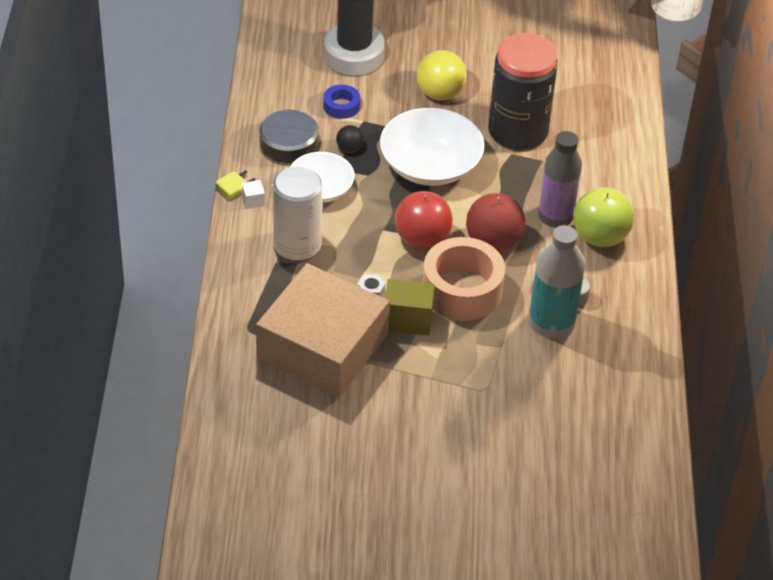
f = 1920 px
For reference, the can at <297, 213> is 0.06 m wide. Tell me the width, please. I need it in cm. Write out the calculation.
Real span = 6.0 cm (as stated)
So the width is 6.0 cm.
